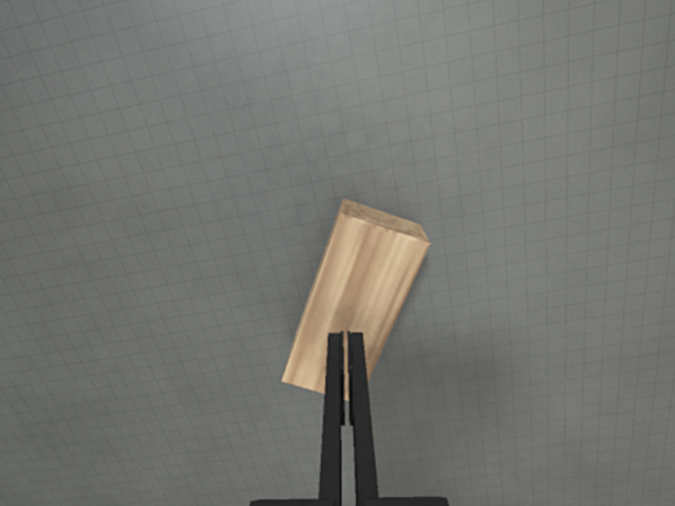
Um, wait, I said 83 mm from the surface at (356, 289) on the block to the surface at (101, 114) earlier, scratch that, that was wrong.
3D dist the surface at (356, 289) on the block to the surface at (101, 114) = 119 mm
